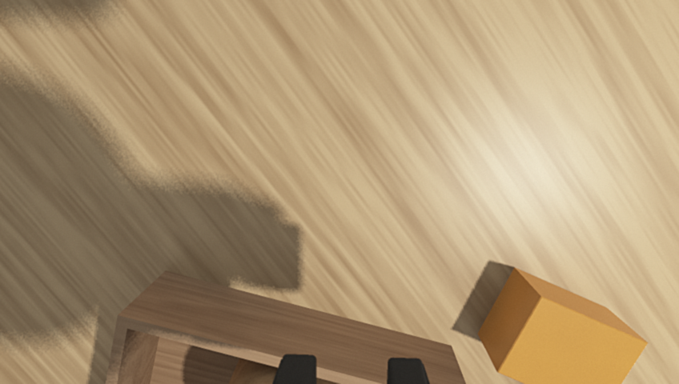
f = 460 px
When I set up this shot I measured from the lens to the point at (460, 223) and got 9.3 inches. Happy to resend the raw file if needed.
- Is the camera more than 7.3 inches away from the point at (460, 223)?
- yes
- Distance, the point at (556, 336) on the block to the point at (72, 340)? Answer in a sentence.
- The segment joining the point at (556, 336) on the block and the point at (72, 340) has a length of 9.9 inches.
